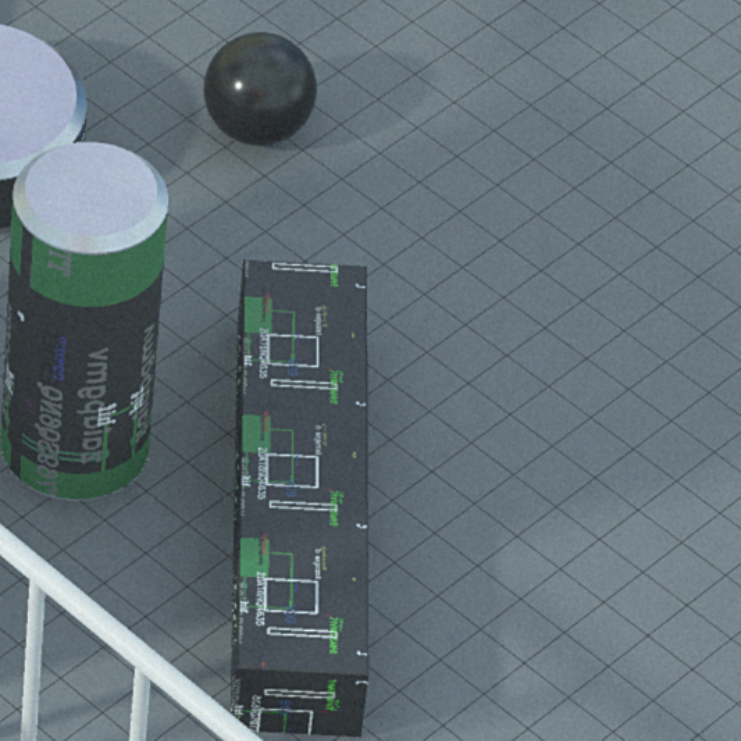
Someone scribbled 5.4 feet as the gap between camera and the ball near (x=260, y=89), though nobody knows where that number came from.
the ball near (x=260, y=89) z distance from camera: 6.7 feet.
